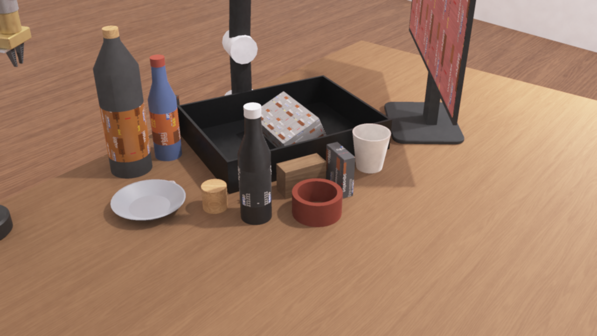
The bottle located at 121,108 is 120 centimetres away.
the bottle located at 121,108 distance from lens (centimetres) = 120
